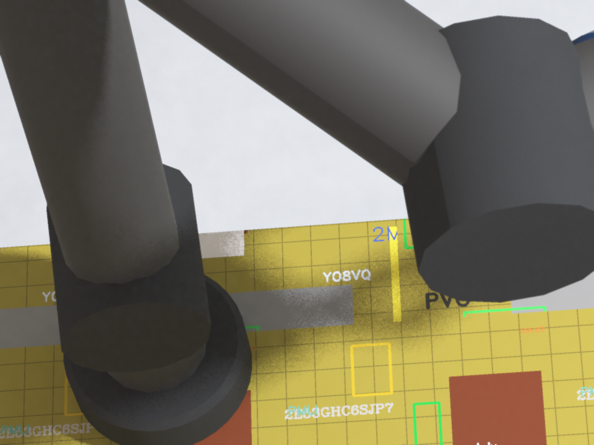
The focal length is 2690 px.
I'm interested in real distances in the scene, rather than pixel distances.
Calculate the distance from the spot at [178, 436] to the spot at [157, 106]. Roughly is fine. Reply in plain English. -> Roughly 120 cm in a straight line.
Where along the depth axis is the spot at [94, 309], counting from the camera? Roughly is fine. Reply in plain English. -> Its depth is about 130 cm.
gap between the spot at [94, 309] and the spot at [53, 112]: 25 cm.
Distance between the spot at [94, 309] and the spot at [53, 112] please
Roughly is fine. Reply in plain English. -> The stated value is 25 cm.
